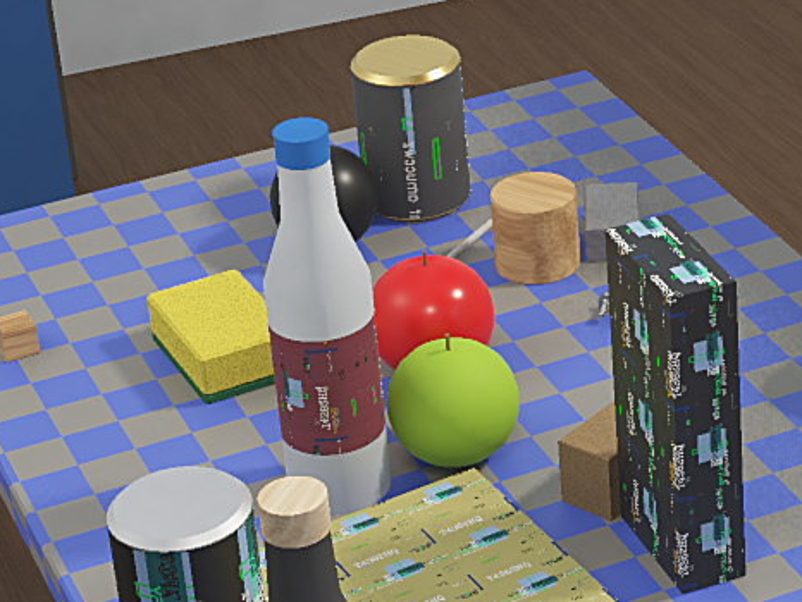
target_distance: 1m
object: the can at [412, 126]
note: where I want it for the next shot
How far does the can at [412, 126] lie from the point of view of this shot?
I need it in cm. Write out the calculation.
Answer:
True size ≈ 12.6 cm
Edges: (403, 36), (418, 221)
Apparent size = sqrt((418 - 403)^2 + (221 - 36)^2) = 186 px
Focal length ≈ 2800 px
Depth = focal length * true size / apparent size = 2800 * 12.6 / 186 = 189.7 cm
